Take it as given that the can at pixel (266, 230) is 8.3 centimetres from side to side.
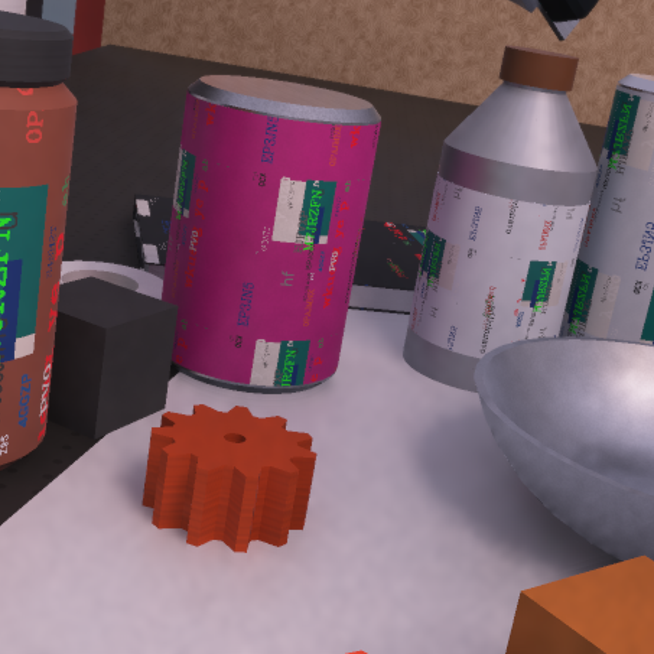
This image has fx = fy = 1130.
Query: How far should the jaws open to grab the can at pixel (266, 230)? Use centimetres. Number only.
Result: 8.3
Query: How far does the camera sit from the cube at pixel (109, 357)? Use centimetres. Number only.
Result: 42.6
